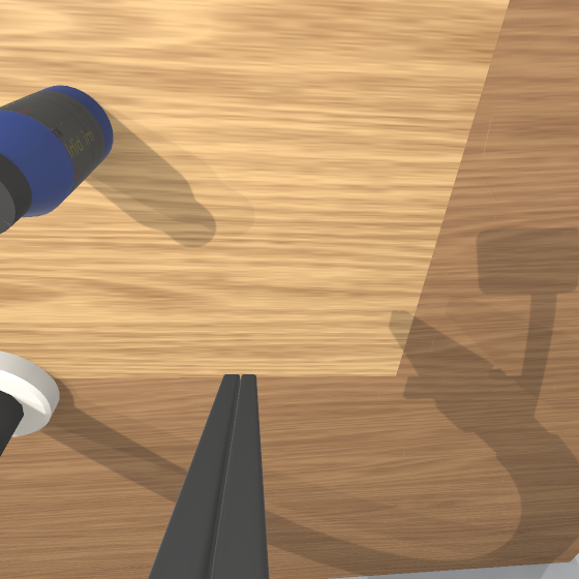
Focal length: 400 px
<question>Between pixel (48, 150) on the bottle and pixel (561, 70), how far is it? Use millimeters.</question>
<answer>approx. 258 millimeters</answer>
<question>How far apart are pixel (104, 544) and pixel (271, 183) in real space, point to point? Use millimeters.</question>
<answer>approx. 539 millimeters</answer>
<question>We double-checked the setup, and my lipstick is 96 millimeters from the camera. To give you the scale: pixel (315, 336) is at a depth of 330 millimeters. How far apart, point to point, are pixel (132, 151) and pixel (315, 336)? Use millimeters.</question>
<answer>approx. 191 millimeters</answer>
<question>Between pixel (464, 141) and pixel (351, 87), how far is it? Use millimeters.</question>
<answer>approx. 78 millimeters</answer>
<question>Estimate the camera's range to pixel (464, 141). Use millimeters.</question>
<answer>approx. 241 millimeters</answer>
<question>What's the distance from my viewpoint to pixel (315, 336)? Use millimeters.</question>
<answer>330 millimeters</answer>
